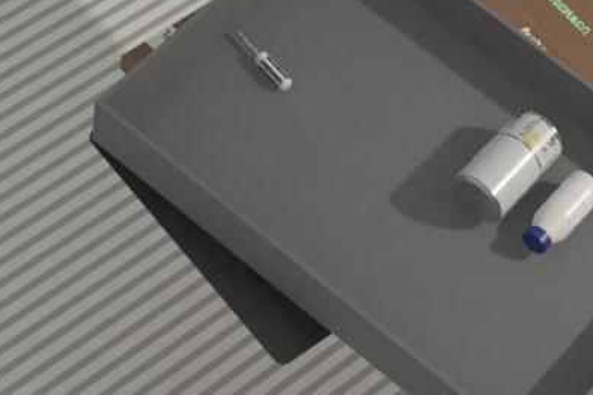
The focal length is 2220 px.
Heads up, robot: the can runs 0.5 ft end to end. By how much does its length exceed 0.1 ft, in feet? 0.4 ft
